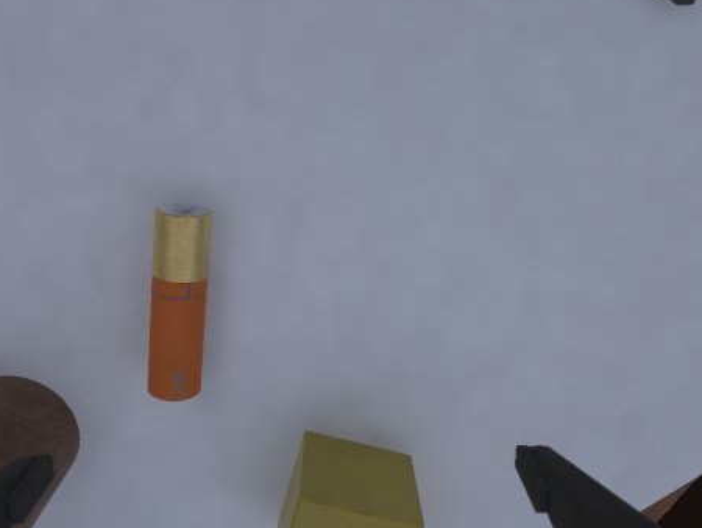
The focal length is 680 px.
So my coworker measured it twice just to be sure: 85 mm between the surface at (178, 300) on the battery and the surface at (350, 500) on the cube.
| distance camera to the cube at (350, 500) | 220 mm. |
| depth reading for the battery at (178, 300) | 219 mm. |
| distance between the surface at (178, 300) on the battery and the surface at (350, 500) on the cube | 85 mm. |
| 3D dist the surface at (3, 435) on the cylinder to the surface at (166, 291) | 68 mm. |
